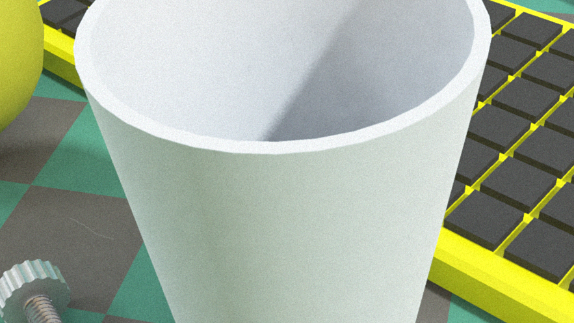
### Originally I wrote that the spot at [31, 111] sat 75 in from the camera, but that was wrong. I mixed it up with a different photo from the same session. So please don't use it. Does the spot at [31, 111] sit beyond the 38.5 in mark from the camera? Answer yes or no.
no

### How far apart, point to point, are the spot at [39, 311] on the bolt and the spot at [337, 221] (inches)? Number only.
4.4

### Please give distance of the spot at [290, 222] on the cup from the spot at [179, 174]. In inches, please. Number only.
0.8

